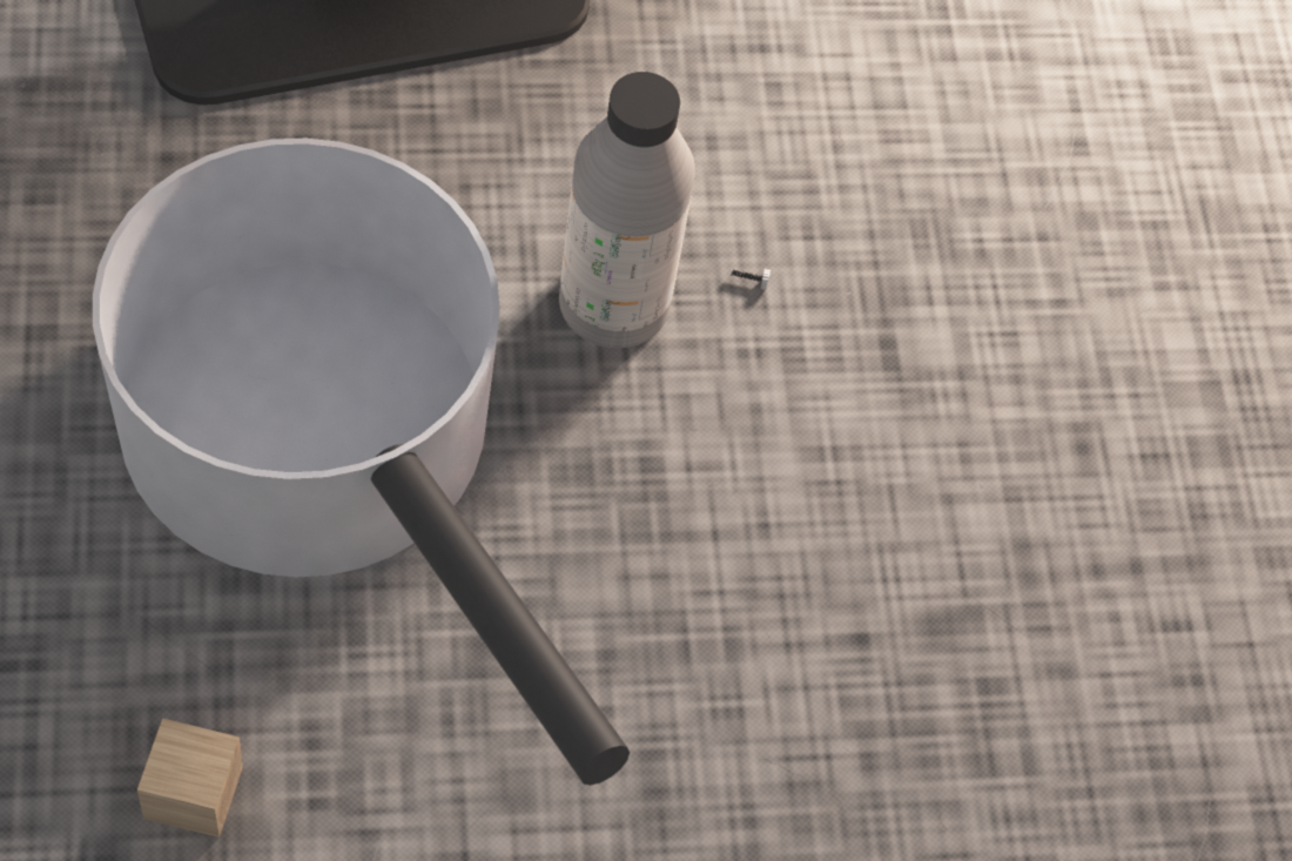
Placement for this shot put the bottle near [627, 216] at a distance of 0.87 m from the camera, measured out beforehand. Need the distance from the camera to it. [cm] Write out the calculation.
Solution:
Depth = 87.0 cm (as stated)
Answer: 87.0 cm
